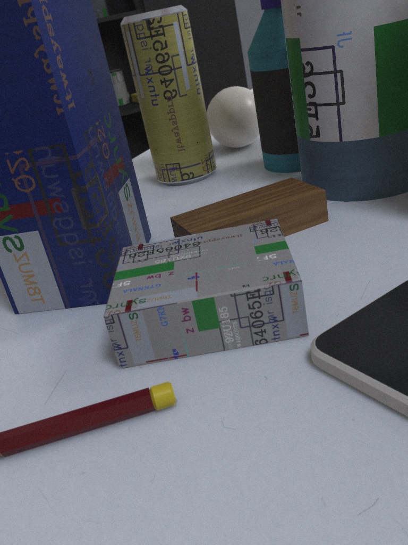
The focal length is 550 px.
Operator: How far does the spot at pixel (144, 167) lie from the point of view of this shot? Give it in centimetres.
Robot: 54.5
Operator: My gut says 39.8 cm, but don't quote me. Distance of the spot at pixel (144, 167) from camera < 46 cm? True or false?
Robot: false
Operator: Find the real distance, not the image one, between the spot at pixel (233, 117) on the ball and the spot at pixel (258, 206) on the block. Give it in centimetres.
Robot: 20.5
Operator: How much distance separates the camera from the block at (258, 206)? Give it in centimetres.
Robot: 32.9
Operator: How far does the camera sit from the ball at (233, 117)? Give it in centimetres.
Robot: 50.6
